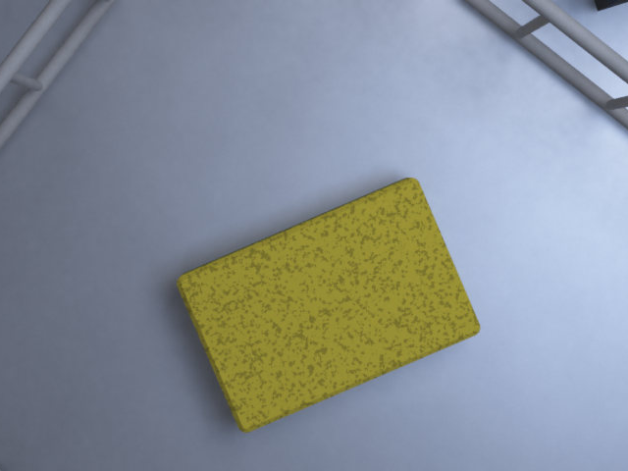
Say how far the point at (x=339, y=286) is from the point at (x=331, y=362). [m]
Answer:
0.033 meters
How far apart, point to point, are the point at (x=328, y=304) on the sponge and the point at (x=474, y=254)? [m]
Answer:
0.072 meters
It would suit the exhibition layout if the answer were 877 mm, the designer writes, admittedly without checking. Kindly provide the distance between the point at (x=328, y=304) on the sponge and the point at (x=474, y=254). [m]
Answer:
0.072 meters
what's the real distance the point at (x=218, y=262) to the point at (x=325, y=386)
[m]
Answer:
0.07 meters
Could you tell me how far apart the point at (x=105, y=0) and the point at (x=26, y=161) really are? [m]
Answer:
0.079 meters
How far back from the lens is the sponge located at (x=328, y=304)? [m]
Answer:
0.689 meters
